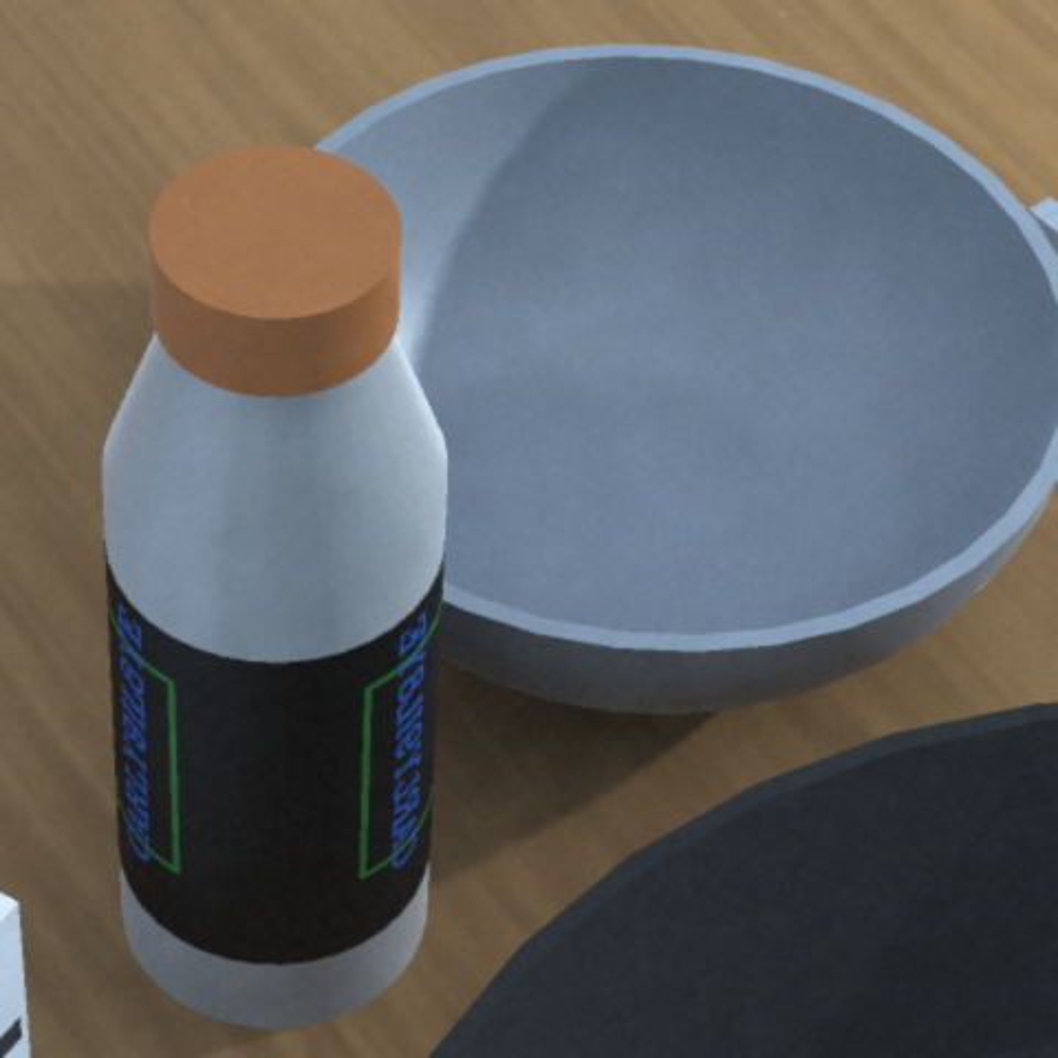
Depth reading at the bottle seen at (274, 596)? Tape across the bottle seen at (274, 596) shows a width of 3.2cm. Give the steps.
True span: about 3.2 cm (from the question)
Opposite edges: (106, 587), (441, 587)
Apparent span = 441 - 106 = 335 px
Focal length: about 3960 px
Depth = focal length * true span / apparent span = 3960 * 3.2 / 335 = 37.8 cm
